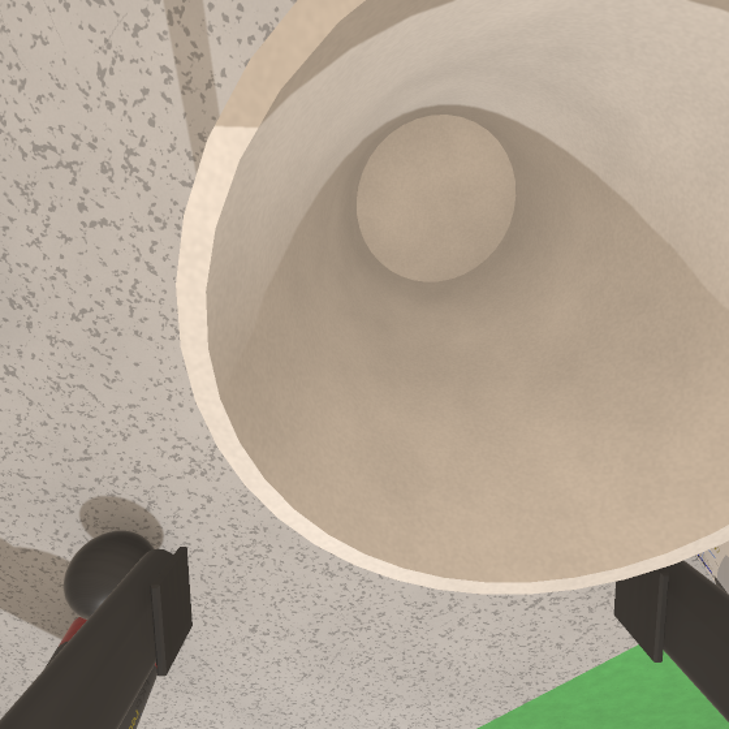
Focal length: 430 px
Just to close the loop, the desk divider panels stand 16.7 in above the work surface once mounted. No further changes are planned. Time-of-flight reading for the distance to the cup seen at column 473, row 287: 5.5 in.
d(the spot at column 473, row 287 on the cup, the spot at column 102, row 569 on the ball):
7.9 in
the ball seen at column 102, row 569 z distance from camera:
7.6 in
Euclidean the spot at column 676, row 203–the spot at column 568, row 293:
1.3 in
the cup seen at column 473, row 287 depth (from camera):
5.5 in
